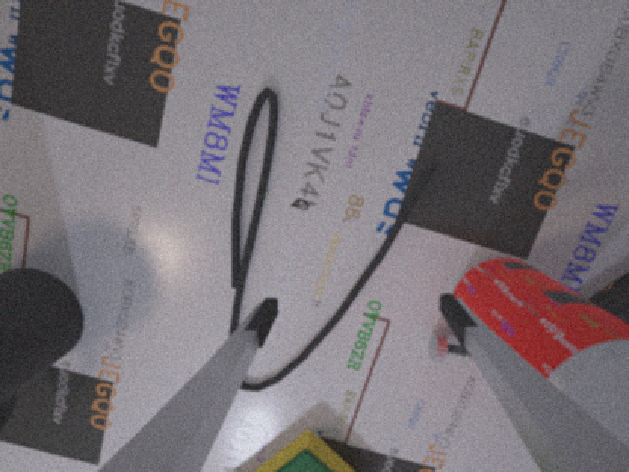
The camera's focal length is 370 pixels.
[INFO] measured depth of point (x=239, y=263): 25.9 cm
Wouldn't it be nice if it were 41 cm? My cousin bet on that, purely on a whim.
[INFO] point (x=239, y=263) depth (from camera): 25.9 cm
